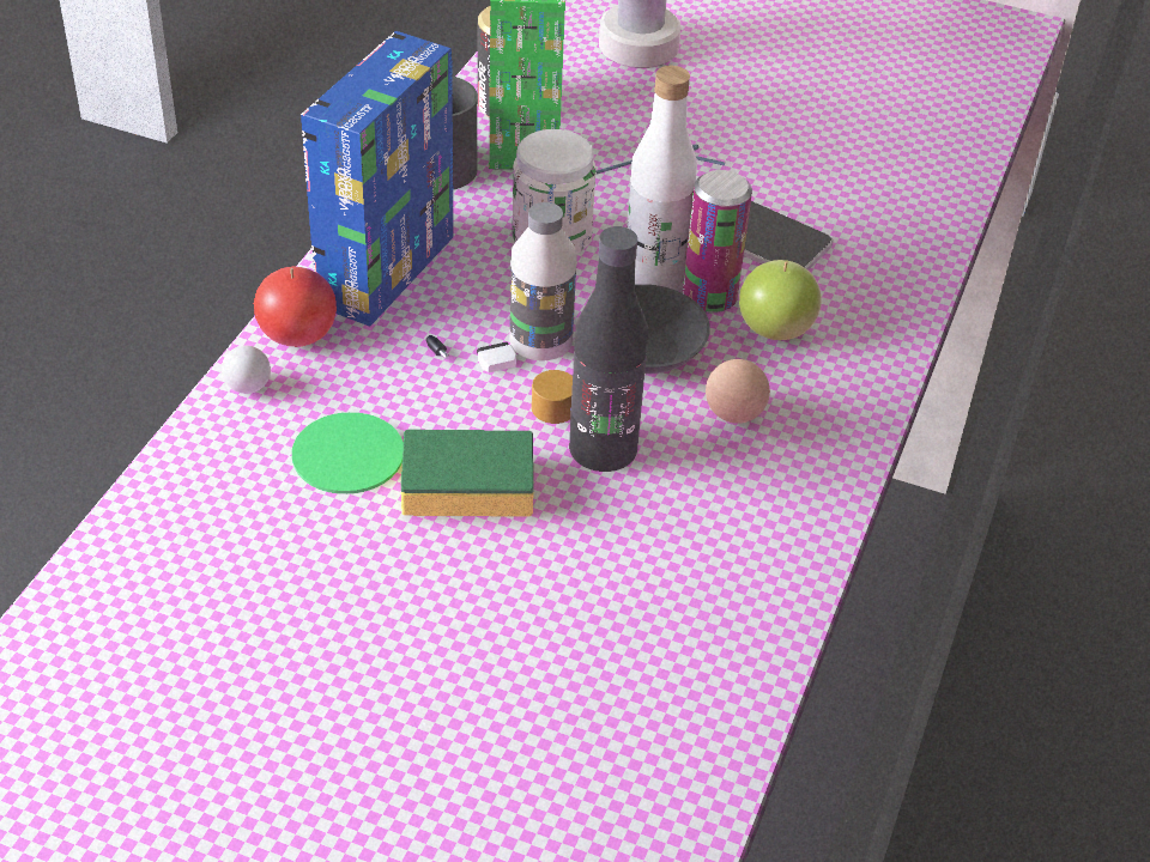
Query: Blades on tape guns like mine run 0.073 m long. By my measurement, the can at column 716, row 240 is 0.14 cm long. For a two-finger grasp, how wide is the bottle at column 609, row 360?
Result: About 0.06 m.
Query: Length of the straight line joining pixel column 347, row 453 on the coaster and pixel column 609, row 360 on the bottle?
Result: Around 0.25 m.
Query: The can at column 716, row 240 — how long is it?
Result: It looks closer to 0.14 m, so I'd double-check that 0.14 cm.
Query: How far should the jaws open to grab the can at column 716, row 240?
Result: I'd say 0.05 m.
